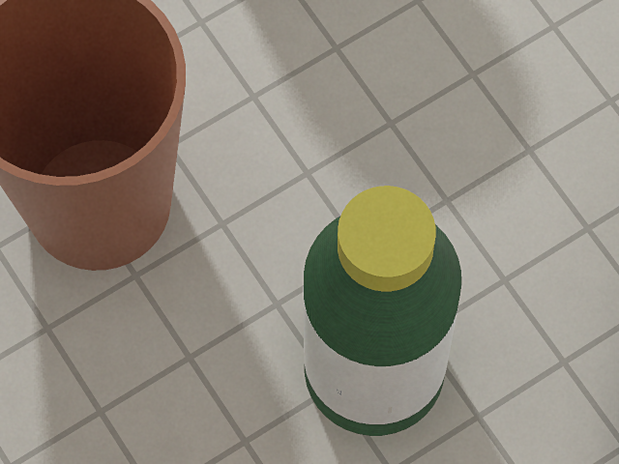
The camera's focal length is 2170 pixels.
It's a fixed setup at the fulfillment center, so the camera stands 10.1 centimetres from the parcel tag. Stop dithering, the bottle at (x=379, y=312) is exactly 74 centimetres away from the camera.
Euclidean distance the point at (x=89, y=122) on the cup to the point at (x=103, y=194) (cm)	10.7
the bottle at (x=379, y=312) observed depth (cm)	74
